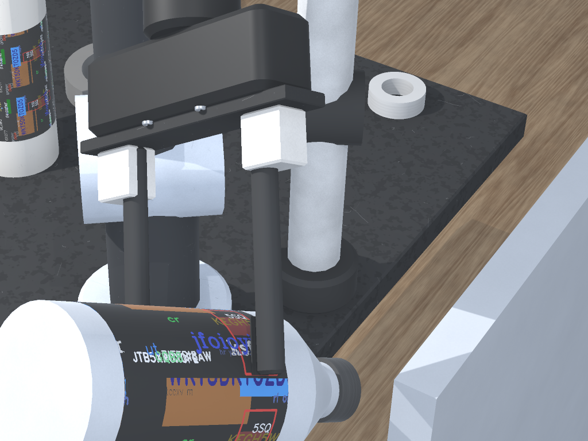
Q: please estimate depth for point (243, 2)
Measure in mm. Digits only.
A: 3204
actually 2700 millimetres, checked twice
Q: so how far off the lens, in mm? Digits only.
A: 2700
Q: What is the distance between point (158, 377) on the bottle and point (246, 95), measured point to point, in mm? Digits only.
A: 103
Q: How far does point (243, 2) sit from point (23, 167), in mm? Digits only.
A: 1709
